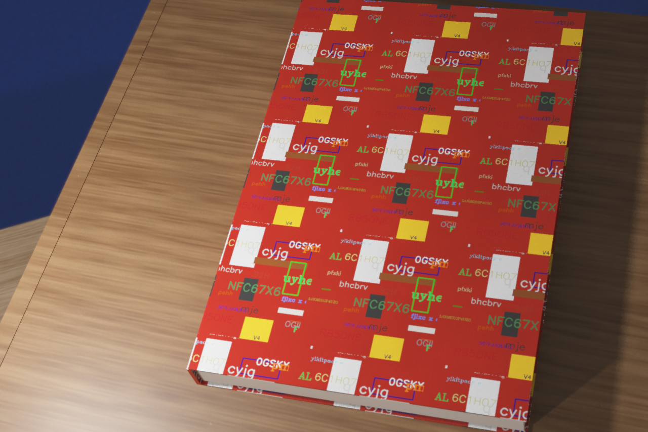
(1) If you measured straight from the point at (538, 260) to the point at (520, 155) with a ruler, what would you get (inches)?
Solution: 2.3
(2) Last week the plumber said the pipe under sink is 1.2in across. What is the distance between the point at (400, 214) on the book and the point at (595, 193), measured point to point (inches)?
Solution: 3.7
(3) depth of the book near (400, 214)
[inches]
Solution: 20.1
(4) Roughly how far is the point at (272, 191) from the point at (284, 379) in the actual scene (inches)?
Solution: 3.9
